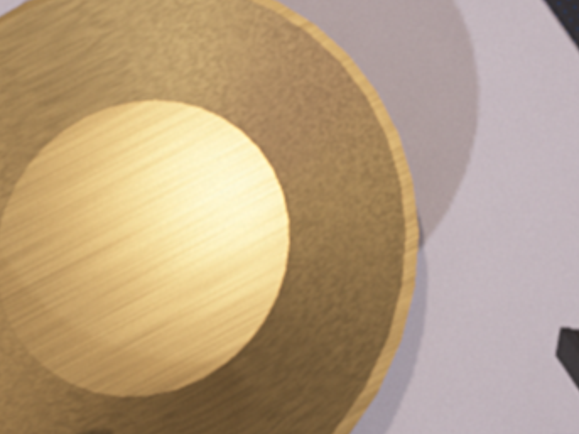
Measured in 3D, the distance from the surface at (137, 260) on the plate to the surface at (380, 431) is 0.08 m.
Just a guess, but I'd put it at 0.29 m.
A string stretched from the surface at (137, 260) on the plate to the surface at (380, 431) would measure 0.08 m.
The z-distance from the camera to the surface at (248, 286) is 0.18 m.
